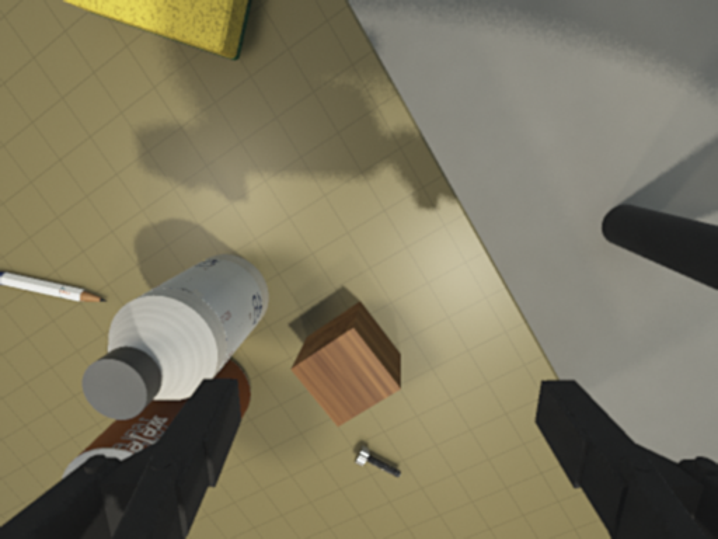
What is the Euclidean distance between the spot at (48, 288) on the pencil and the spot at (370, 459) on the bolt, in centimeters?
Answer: Approximately 27.4cm.
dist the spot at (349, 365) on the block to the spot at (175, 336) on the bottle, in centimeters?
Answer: Approximately 10.6cm.
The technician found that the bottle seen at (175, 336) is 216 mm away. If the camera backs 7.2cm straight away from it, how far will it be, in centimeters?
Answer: 28.8cm.
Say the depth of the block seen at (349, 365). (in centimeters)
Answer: Approximately 27.5cm.
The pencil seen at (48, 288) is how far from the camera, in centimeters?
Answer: Approximately 32.6cm.
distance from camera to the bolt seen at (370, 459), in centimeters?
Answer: Approximately 34cm.
